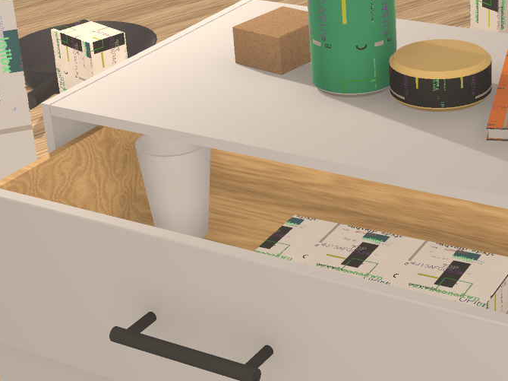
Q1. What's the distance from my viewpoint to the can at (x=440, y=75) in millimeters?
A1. 1014 millimetres from the camera.

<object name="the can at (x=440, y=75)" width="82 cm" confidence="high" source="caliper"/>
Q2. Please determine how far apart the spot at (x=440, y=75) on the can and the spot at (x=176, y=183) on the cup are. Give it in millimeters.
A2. Approximately 264 millimetres.

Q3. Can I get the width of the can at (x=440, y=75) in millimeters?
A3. It looks closer to 82 millimetres, so I'd double-check that 82 cm.

